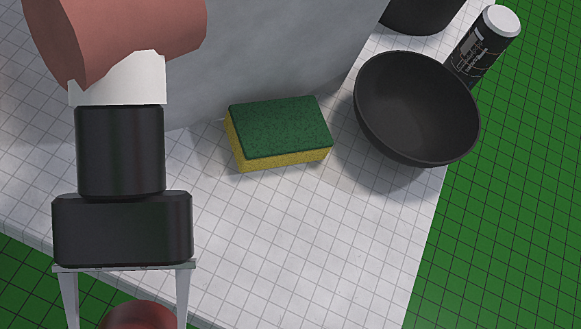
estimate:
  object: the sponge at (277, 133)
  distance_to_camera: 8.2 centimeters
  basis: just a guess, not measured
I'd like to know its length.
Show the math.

Depth ≈ 79.0 cm
Endpoints: (229, 140), (325, 124)
Span in the image = sqrt((325 - 229)^2 + (140 - 124)^2) = 97 px
Focal length ≈ 680 px
True span = depth * span in the image / focal length = 79.0 * 97 / 680 = 11.3 cm
